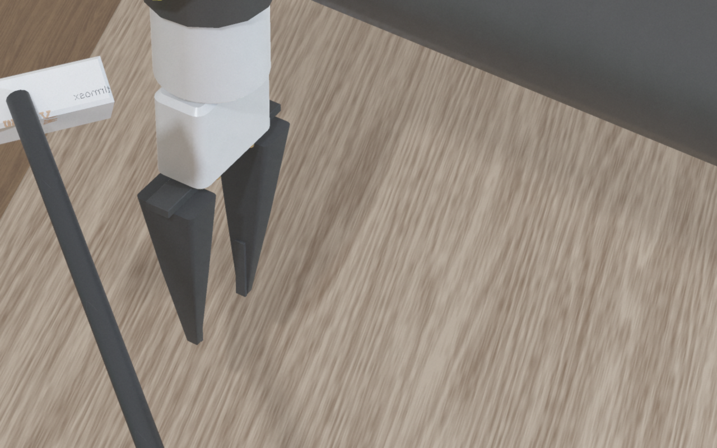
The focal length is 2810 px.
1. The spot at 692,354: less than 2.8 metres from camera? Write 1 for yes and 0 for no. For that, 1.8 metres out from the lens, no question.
1
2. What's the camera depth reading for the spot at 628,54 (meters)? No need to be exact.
1.18 metres.
